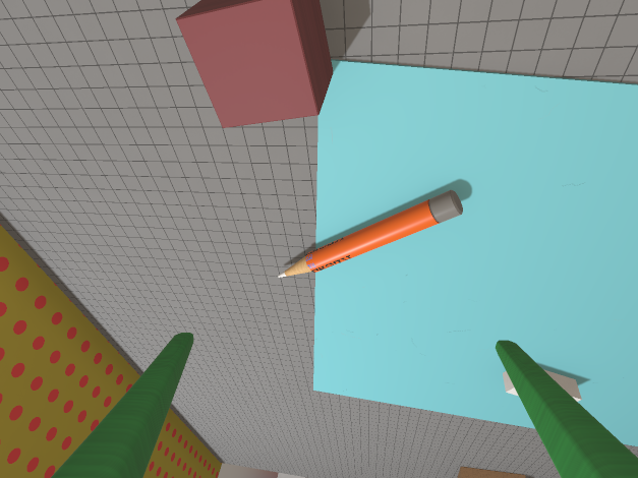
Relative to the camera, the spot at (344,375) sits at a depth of 15.5 in.
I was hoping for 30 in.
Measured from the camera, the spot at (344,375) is 15.5 in away.
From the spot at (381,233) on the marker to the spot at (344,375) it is 8.8 in.
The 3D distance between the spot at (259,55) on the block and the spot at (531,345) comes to 11.5 in.
